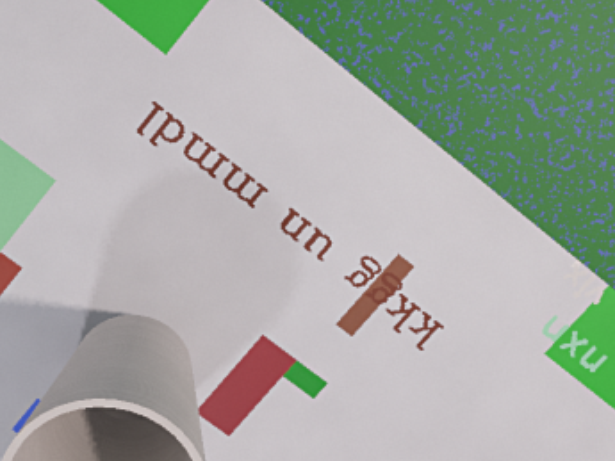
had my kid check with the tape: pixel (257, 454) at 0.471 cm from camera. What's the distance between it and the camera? 0.471 cm can't be right. It looks like about 0.471 m.
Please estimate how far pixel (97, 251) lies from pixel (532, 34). Roughly 0.203 m in a straight line.
